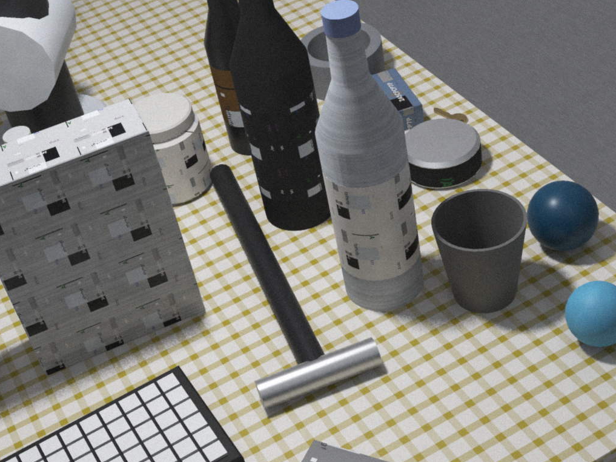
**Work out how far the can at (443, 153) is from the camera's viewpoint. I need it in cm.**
113.8 centimetres

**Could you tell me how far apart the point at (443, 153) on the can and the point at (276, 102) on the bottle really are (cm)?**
20.4 centimetres

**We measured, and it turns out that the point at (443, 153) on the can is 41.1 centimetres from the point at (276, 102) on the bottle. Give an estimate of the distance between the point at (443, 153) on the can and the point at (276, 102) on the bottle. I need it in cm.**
41.1 centimetres

